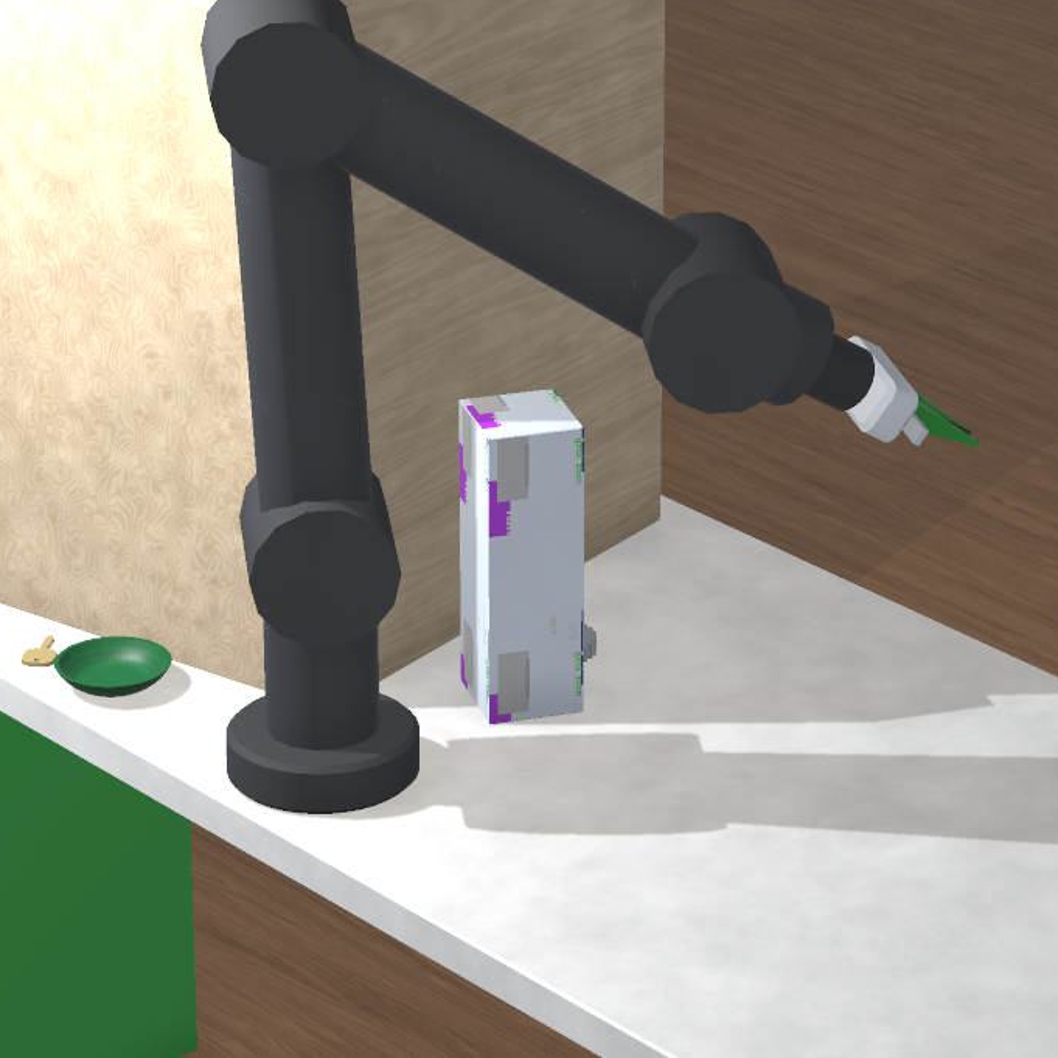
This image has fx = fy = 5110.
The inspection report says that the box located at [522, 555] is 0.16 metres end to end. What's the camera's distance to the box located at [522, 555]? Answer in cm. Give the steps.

True size = 16.0 cm, as given
Endpoints: (521, 394), (523, 718)
Size in the image = sqrt((523 - 521)^2 + (718 - 394)^2) = 324 px
Distance = focal length * true size / size in the image = 5110 * 16.0 / 324 = 252.3 cm
